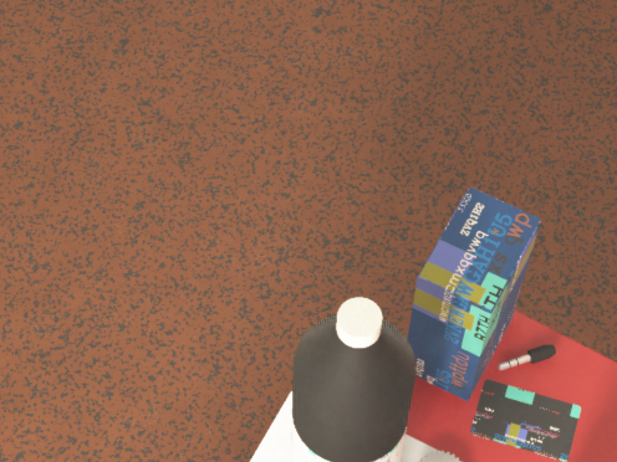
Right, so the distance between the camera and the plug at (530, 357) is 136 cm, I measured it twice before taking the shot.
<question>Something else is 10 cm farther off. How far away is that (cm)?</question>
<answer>146</answer>
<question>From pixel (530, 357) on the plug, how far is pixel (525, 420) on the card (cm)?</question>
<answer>5.8</answer>
